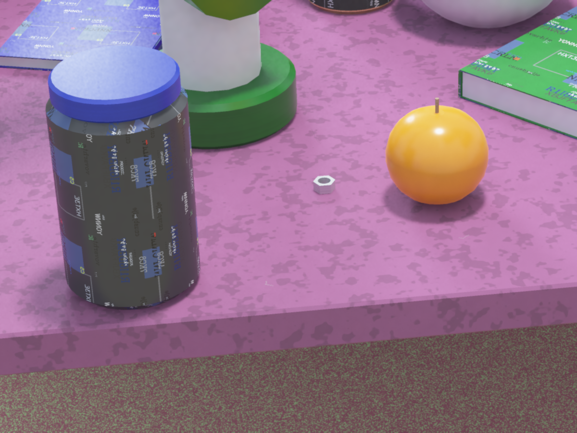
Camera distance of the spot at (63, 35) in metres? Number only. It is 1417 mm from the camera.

1.417

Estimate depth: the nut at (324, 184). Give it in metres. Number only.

1.199

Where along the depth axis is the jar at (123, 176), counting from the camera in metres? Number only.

1.035

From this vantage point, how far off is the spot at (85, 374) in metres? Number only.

2.401

